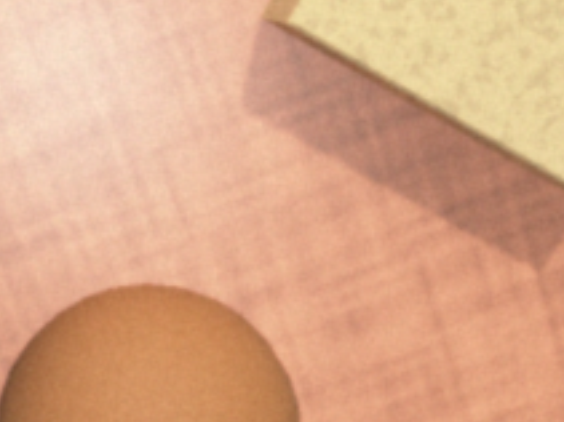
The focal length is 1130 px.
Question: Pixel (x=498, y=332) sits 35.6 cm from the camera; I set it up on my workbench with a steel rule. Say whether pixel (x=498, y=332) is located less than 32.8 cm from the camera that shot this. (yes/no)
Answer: no

